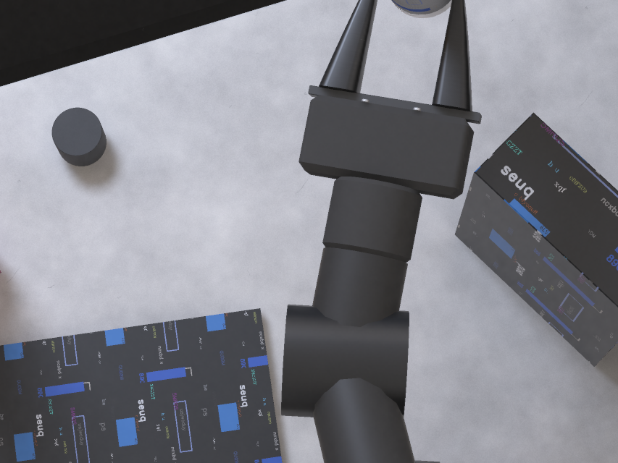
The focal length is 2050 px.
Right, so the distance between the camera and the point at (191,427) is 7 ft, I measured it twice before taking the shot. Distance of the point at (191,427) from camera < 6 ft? no
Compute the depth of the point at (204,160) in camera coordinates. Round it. 7 ft
